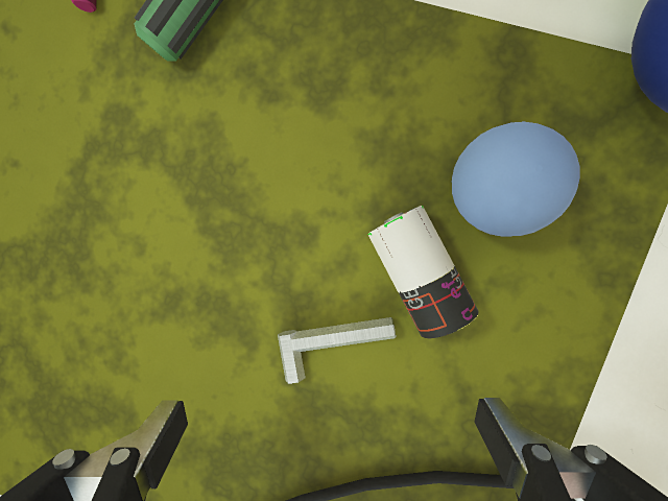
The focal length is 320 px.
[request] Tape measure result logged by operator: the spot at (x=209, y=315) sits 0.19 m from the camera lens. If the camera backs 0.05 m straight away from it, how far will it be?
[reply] 0.24 m
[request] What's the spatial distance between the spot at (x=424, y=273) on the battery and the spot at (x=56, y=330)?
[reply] 0.229 m
